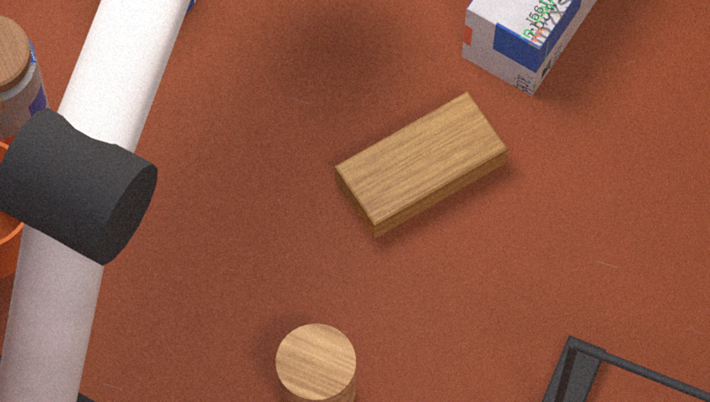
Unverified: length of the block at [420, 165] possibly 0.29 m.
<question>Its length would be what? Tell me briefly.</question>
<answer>Somewhere around 0.12 m.</answer>
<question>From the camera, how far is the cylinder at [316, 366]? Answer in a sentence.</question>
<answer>I'd estimate 1.72 m.</answer>
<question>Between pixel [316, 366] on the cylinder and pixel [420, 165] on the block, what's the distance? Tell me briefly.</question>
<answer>Approximately 0.19 m.</answer>
